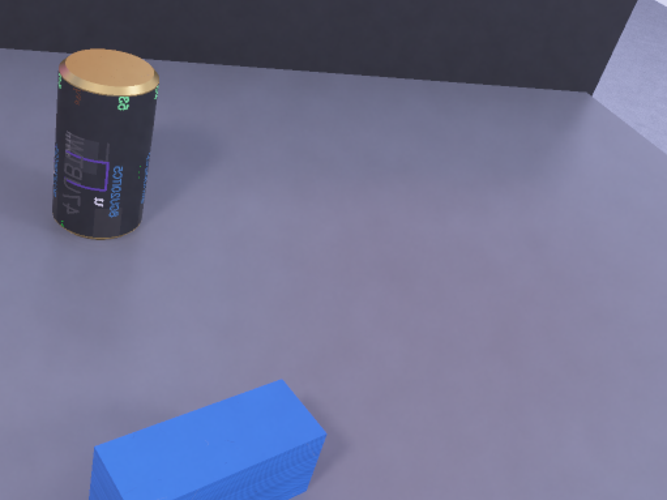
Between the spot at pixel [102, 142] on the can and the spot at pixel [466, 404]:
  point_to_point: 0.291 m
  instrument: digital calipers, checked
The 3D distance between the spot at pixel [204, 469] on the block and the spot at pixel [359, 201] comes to 0.363 m.
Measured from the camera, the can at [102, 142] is 0.491 m away.
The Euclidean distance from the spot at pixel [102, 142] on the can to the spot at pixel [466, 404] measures 0.291 m.
